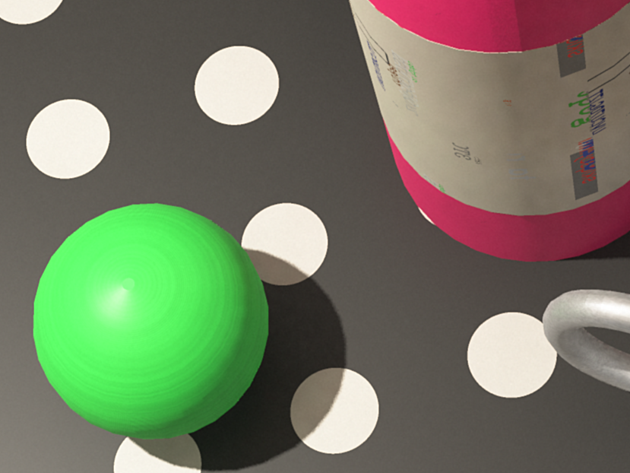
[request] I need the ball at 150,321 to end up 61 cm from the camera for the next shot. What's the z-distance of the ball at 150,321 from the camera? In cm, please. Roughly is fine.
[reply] 76 cm
